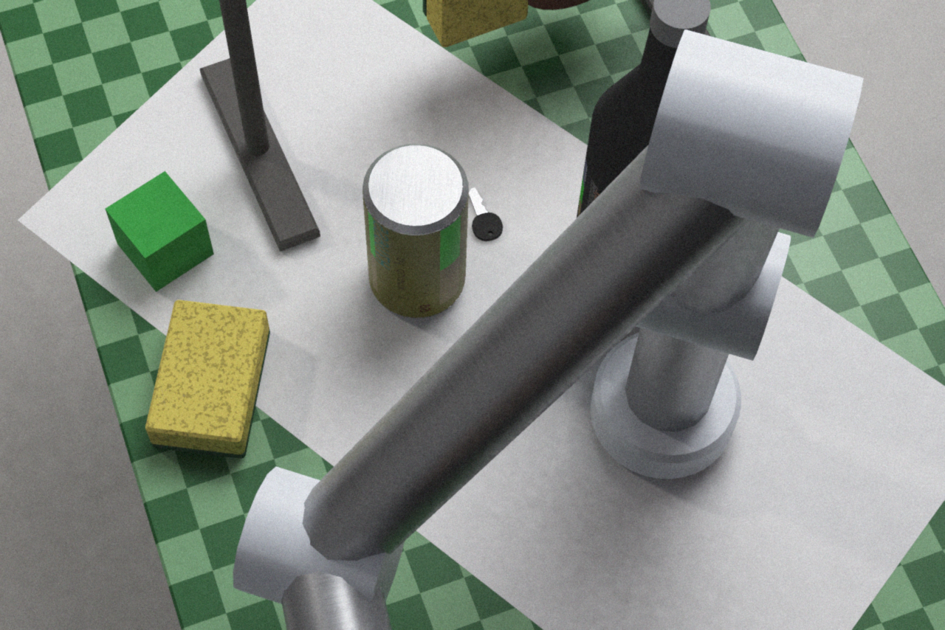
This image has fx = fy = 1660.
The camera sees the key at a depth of 45.4 inches.
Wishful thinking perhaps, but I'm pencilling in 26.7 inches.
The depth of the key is 45.4 inches.
